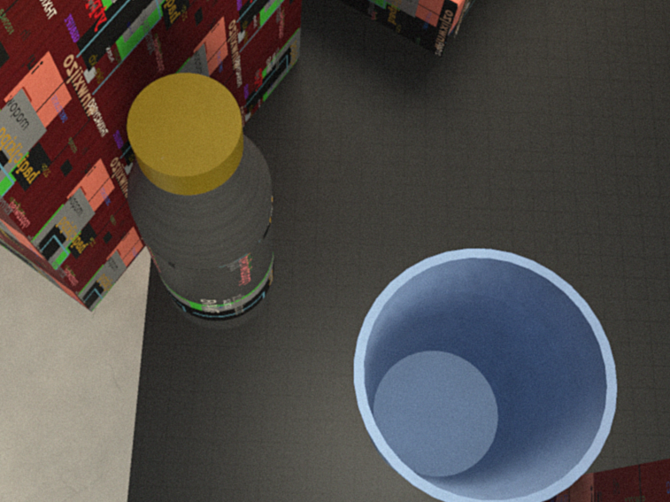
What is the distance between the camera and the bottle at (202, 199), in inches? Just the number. 9.5
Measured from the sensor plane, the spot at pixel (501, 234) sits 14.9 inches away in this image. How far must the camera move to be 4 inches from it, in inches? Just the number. 10.9
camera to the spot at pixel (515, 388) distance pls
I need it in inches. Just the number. 13.1
